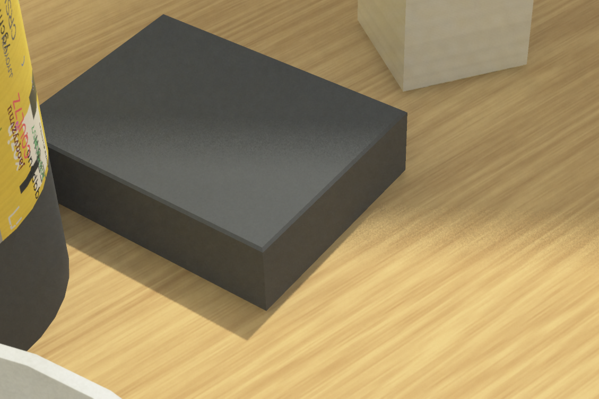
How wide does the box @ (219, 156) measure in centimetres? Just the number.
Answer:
9.5
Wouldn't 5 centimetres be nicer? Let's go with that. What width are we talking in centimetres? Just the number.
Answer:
9.5
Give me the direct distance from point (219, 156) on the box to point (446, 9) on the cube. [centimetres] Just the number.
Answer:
9.1
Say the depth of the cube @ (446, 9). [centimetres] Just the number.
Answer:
40.9
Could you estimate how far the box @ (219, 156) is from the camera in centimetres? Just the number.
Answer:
37.1
